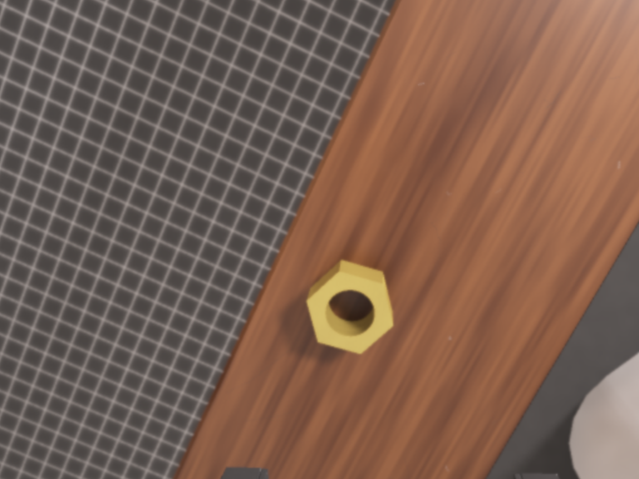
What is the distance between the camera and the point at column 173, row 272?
roughly 125.1 cm

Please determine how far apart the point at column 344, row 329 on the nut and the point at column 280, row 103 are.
roughly 92.7 cm

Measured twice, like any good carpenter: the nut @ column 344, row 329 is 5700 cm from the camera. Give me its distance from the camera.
That 5700 cm doesn't fit this picture. I'd estimate 27.6 cm.

